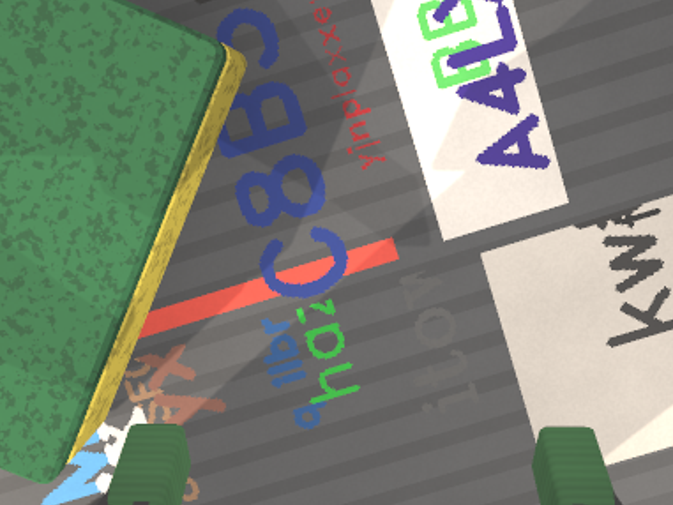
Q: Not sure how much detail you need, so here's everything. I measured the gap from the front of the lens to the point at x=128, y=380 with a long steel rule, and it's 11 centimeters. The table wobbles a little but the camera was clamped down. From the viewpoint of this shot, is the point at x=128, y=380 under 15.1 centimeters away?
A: Yes.
